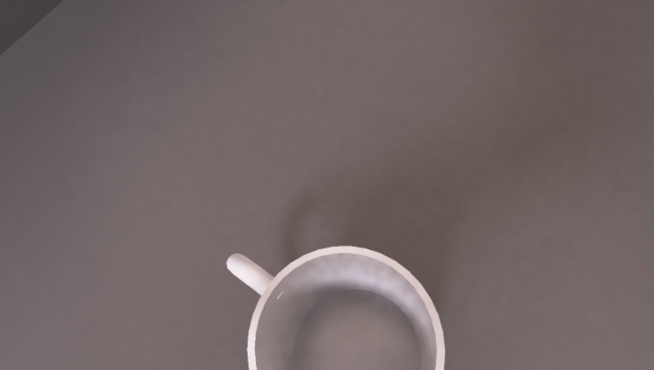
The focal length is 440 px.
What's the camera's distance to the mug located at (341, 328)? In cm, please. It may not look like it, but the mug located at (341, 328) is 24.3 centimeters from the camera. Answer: 24.3 centimeters from the camera.
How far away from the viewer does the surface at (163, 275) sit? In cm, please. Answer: 27.2 centimeters.
